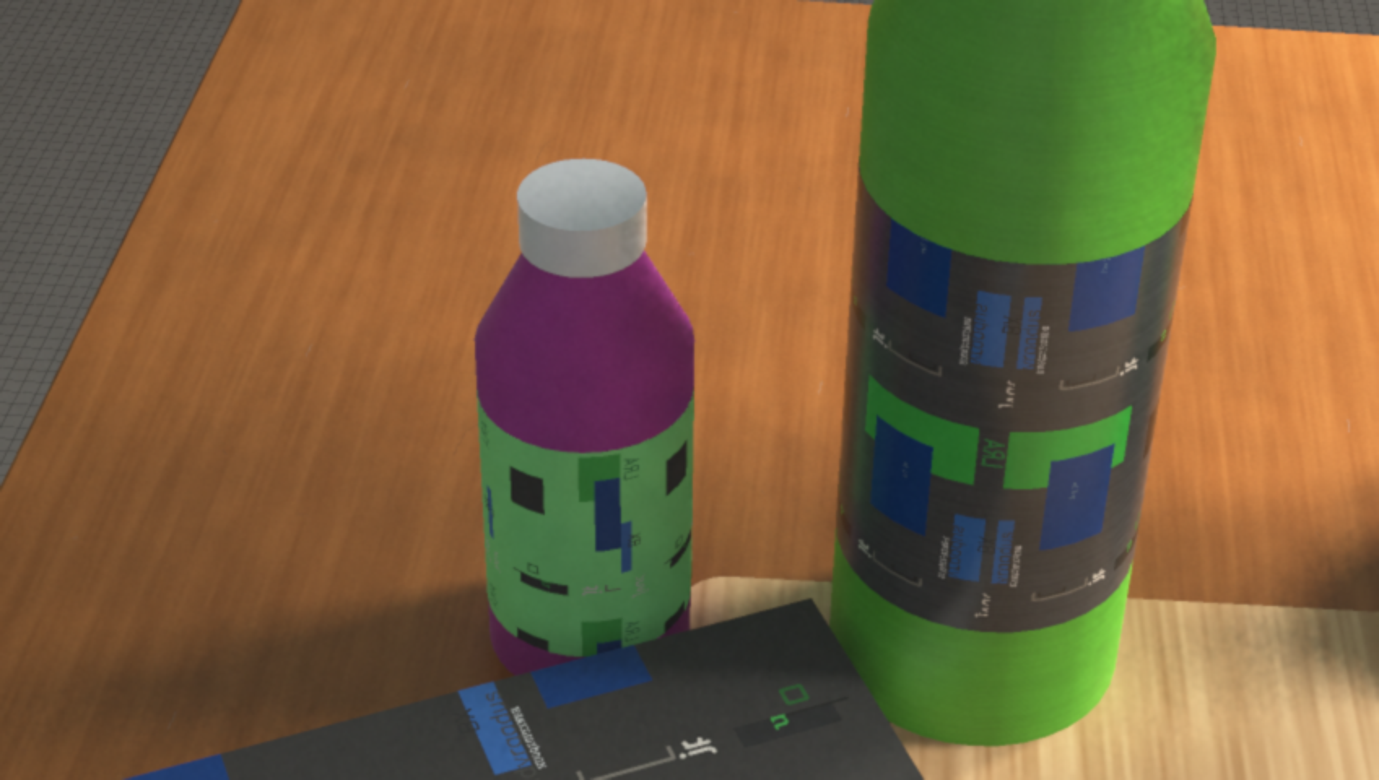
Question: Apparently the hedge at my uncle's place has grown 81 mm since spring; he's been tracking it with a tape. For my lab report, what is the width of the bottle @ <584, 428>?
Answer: approx. 52 mm

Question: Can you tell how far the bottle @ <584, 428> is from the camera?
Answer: approx. 584 mm

